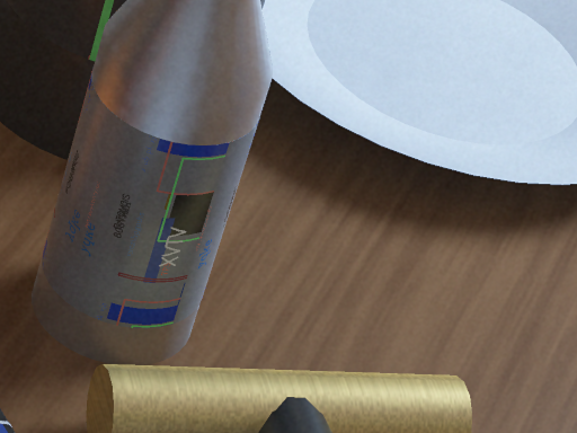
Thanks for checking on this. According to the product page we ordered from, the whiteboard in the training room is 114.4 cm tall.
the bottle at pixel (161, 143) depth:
79.1 cm
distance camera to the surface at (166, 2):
77.9 cm
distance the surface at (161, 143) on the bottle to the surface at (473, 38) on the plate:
26.5 cm
